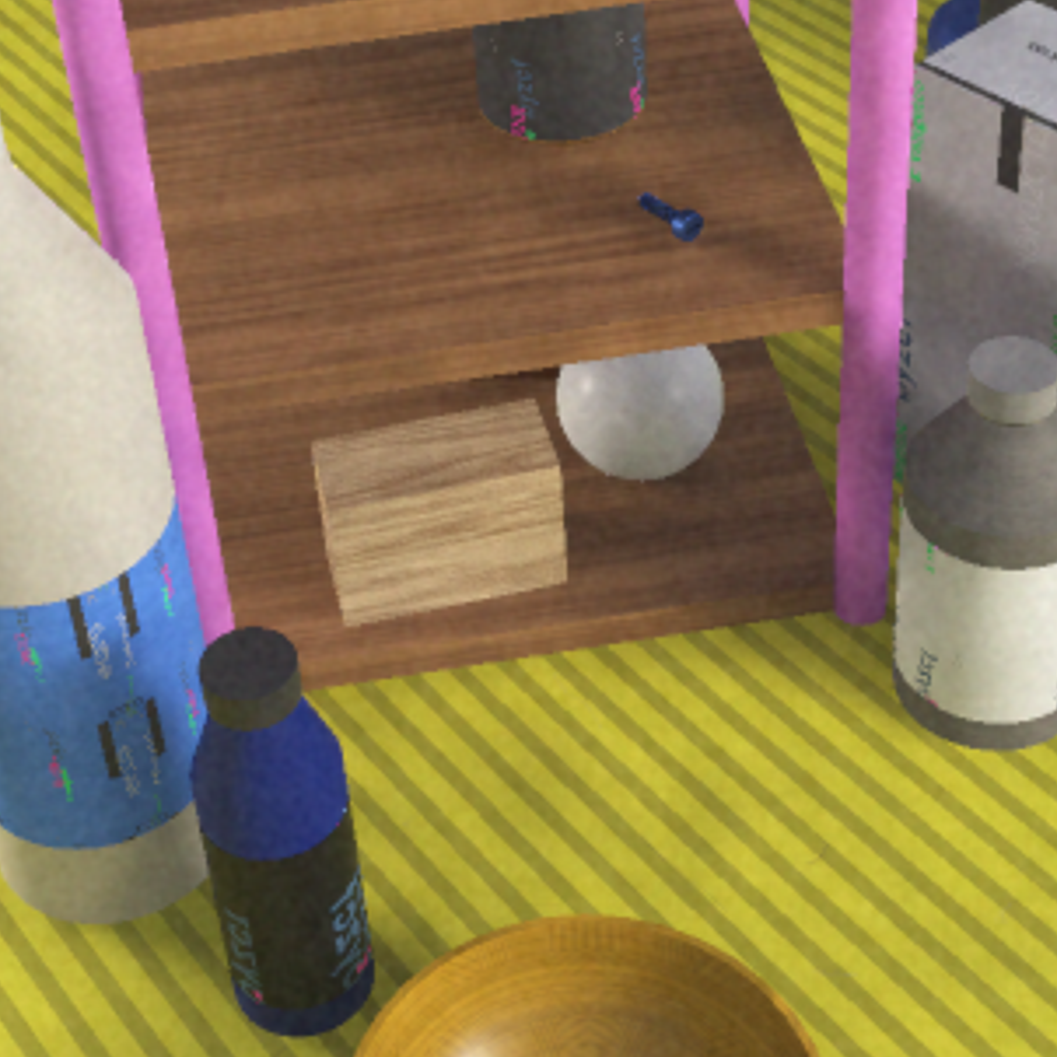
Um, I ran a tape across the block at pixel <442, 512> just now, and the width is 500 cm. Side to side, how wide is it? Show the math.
500 cm can't be right, so I'll go by the picture.
Distance ≈ 87.0 cm
Edges: (326, 534), (556, 488)
Size in pixels = √((556 - 326)² + (534 - 488)²) = 235 px
Focal length ≈ 2330 px
Real size = distance · size in pixels / focal length = 87.0 · 235 / 2330 = 8.8 cm
